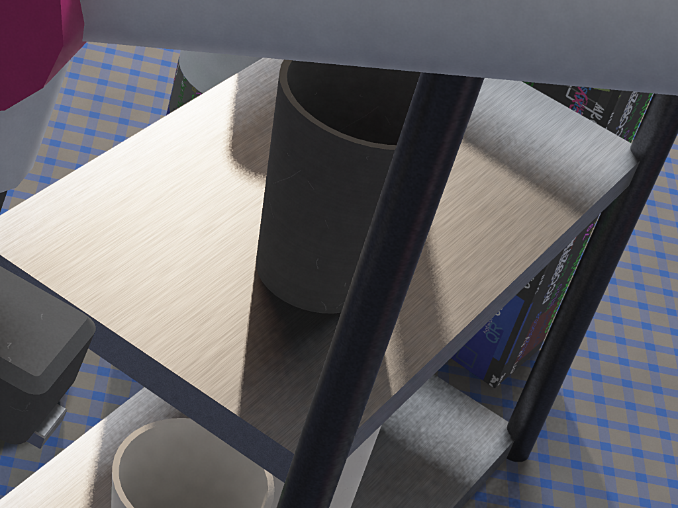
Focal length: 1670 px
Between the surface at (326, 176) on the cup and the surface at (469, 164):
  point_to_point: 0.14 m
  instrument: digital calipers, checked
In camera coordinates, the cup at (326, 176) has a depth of 0.509 m.
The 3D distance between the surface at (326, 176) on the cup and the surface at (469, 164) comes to 0.14 m.
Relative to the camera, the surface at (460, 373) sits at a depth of 0.817 m.
